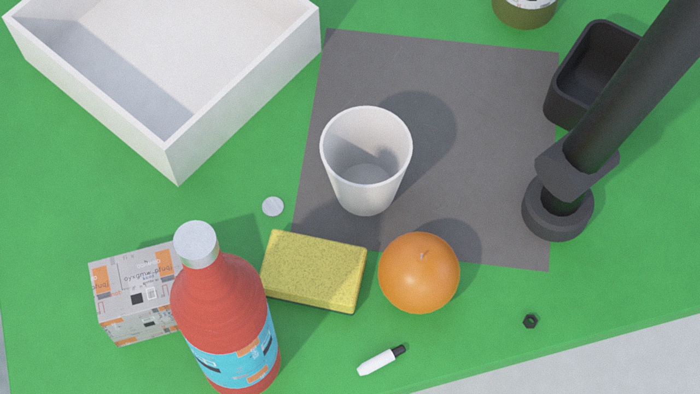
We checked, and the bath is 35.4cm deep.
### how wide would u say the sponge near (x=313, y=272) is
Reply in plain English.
I'd say 6.9cm.

